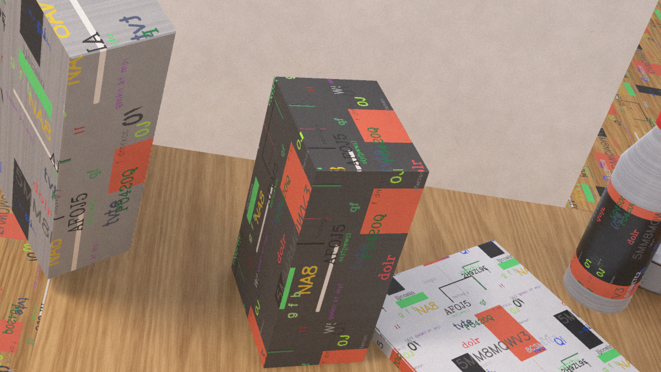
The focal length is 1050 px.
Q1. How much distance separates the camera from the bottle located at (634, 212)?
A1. roughly 733 mm

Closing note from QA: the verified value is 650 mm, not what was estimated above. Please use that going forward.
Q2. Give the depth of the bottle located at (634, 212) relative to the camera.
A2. 650 mm

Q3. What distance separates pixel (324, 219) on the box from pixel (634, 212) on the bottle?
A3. roughly 227 mm

